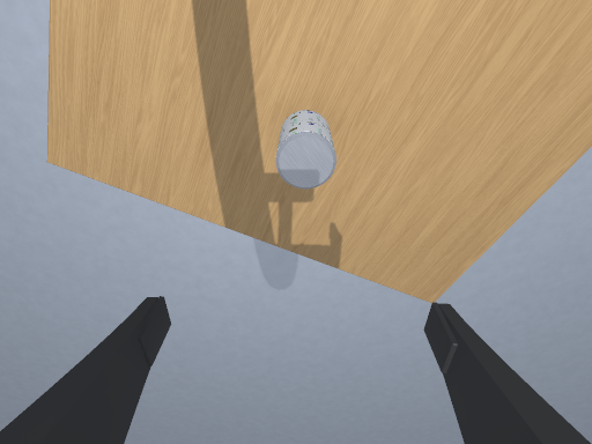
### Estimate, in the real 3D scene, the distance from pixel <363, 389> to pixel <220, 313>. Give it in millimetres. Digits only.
1294

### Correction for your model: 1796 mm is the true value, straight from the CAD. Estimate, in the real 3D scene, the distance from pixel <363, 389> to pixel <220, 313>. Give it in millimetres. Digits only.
1796

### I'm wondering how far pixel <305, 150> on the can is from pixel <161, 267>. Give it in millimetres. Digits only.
2259

